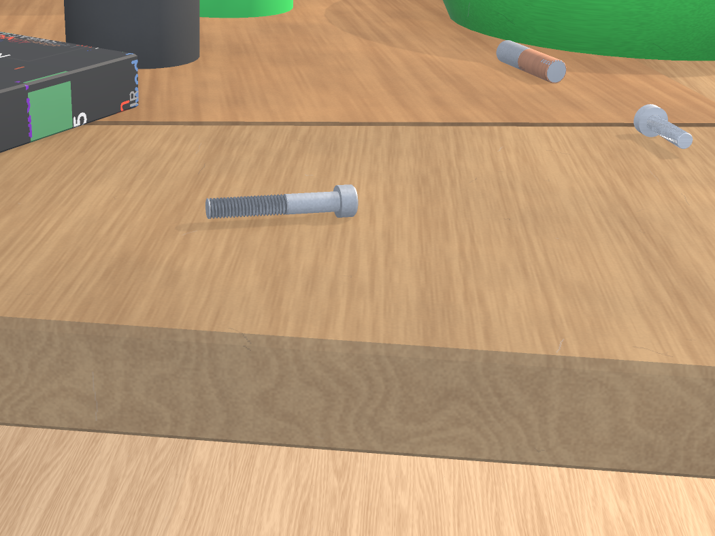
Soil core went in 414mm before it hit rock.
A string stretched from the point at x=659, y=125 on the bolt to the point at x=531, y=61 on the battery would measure 101mm.
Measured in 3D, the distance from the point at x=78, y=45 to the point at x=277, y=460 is 1371mm.
